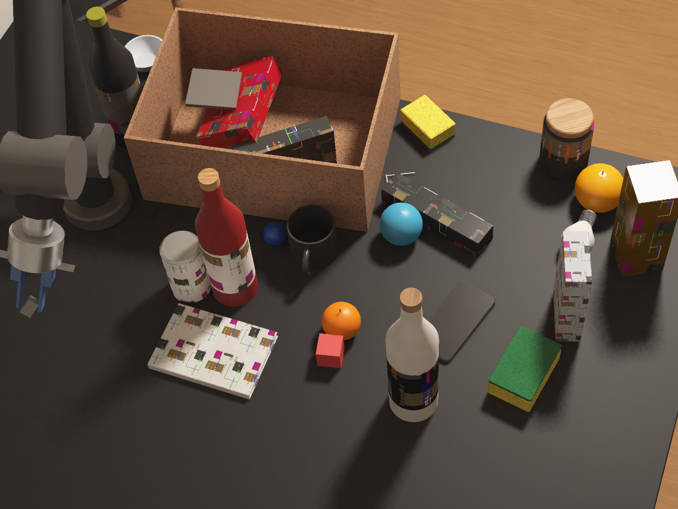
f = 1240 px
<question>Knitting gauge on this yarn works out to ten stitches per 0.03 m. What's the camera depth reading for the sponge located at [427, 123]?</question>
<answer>That's 2.18 m.</answer>
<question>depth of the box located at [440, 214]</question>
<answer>2.06 m or so.</answer>
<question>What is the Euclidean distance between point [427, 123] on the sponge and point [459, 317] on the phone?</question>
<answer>approx 0.39 m</answer>
